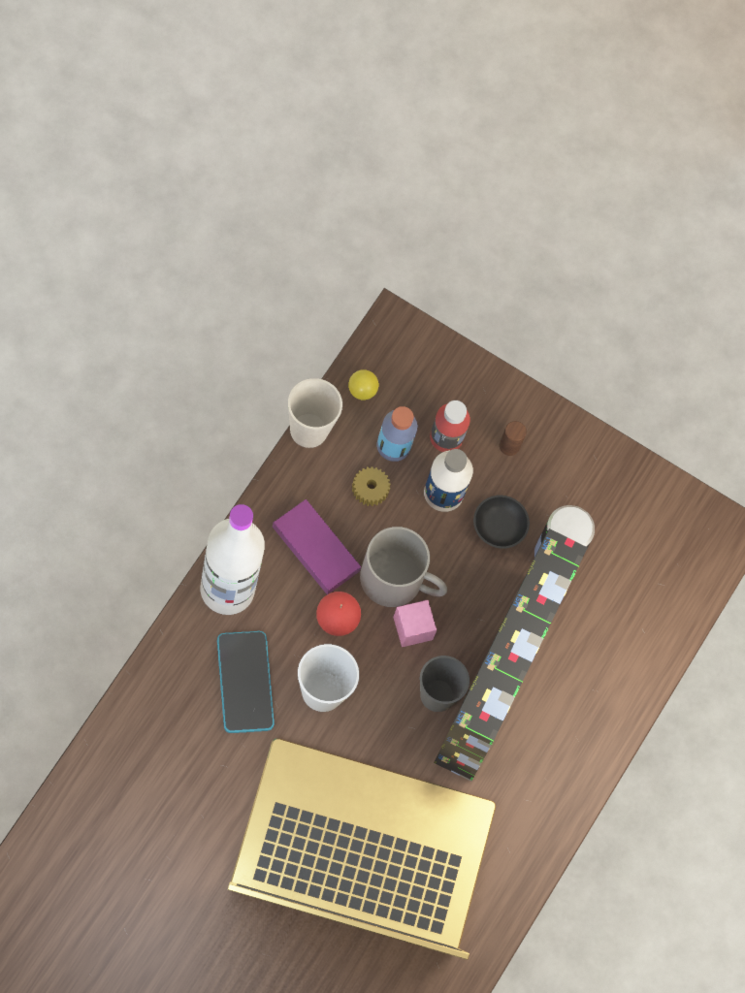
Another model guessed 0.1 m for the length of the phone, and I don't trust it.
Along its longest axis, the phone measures 0.14 m.
